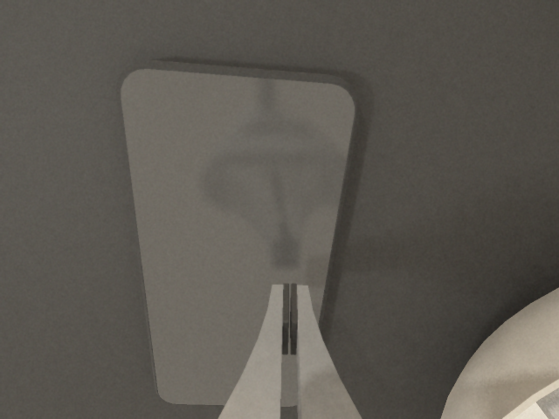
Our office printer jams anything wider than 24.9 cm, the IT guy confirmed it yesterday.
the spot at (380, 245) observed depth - 12.7 cm
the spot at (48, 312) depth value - 13.7 cm
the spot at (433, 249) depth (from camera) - 12.8 cm
